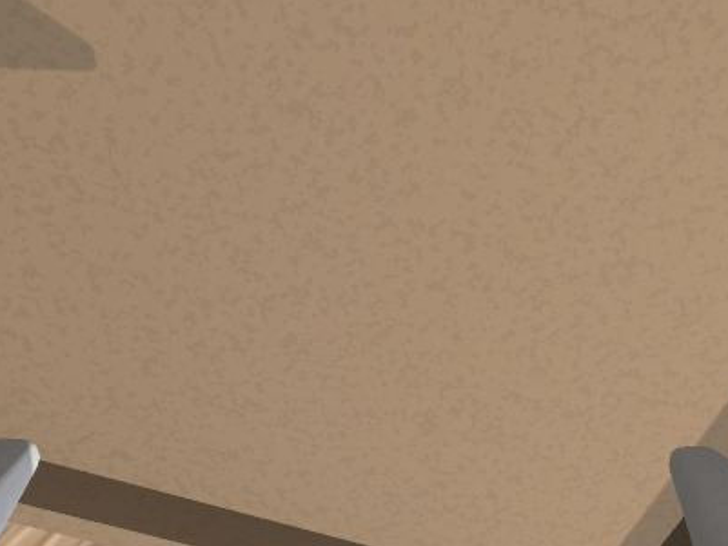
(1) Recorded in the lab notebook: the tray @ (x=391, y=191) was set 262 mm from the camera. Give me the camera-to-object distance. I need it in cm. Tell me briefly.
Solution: Using the given value, 26.2 cm.
